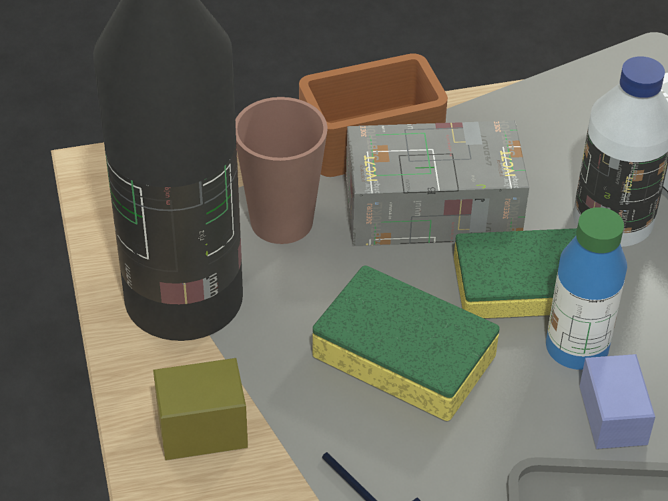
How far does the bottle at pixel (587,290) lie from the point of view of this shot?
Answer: 42 inches.
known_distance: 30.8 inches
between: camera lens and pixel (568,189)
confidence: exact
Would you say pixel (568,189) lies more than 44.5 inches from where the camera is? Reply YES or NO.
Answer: NO.
